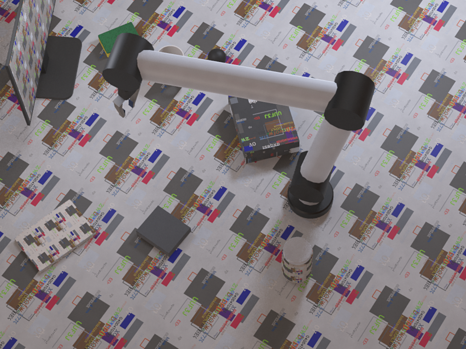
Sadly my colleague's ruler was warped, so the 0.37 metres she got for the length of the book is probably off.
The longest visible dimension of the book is 0.19 metres.
